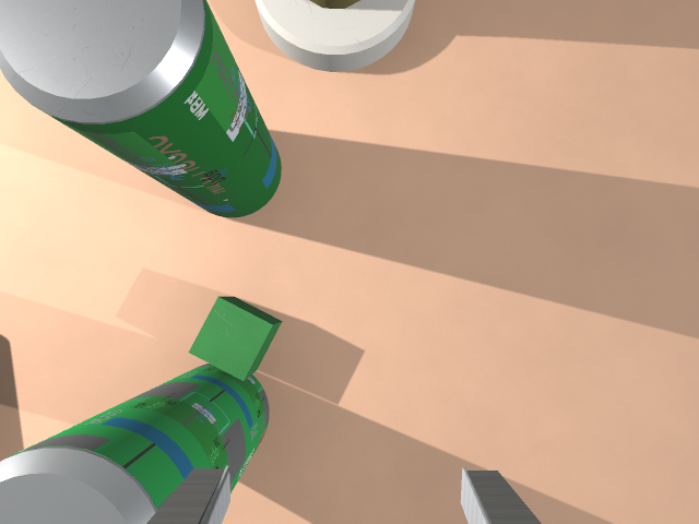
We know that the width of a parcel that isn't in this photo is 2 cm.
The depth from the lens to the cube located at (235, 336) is 20 cm.
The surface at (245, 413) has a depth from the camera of 18 cm.
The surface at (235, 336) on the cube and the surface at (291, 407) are 5 cm apart.
